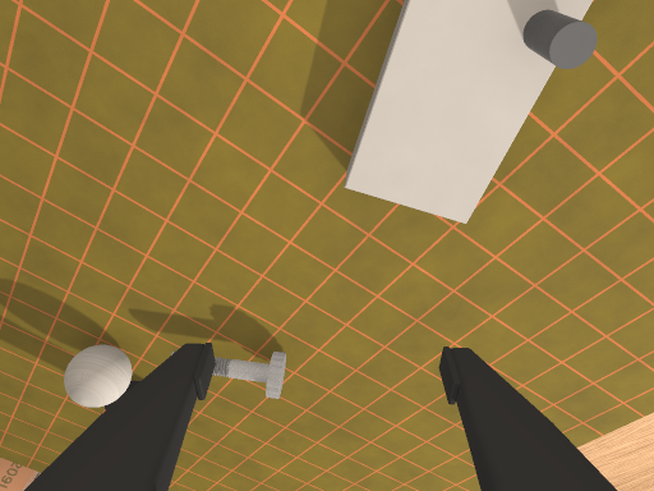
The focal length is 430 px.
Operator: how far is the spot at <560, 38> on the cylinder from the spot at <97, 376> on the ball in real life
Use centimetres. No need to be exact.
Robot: 49
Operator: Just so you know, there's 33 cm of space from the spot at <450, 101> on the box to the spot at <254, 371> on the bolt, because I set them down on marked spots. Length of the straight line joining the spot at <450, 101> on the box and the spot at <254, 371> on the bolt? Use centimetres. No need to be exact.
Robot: 33
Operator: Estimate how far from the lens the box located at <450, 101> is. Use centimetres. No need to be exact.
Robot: 28
